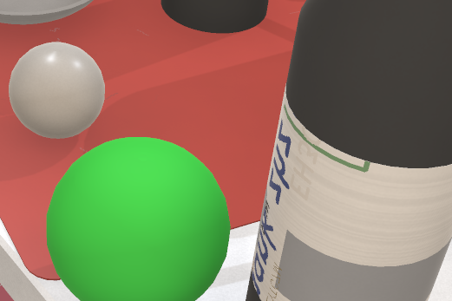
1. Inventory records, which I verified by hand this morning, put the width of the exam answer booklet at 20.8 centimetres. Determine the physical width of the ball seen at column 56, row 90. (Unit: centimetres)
4.2 cm
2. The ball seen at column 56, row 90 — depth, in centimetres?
40 cm
